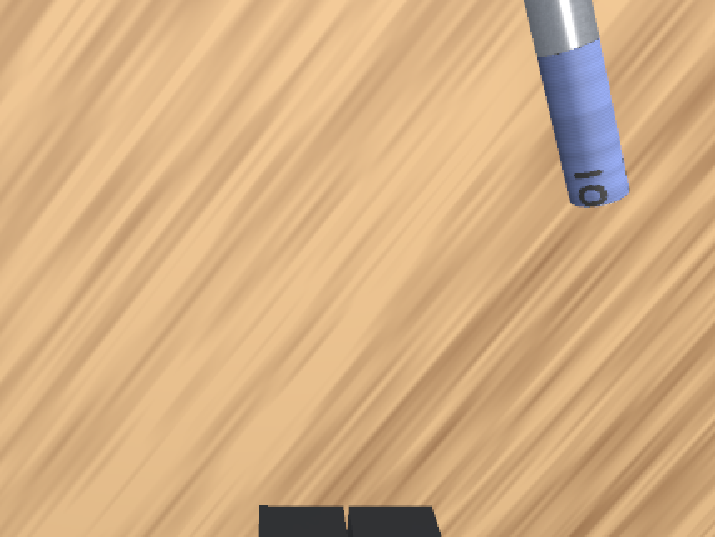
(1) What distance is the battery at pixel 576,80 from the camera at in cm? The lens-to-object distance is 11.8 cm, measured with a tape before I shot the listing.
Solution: 11.8 cm
